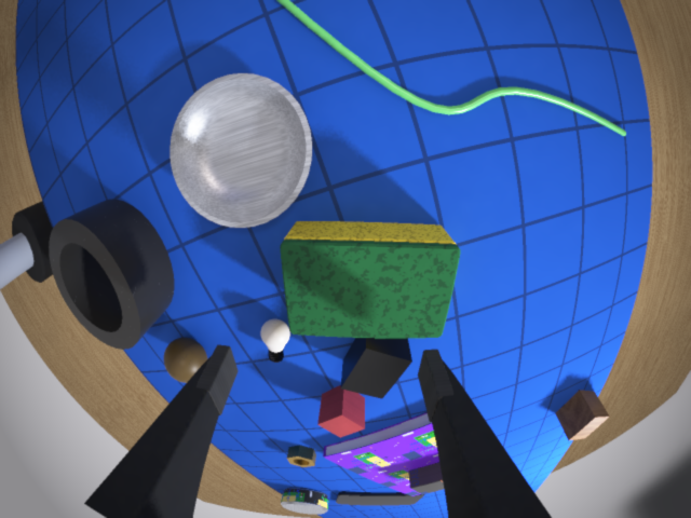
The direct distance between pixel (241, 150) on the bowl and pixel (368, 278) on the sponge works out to 4 inches.
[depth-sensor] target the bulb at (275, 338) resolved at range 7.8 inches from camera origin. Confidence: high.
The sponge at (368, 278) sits 6 inches from the camera.
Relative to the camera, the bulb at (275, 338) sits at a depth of 7.8 inches.
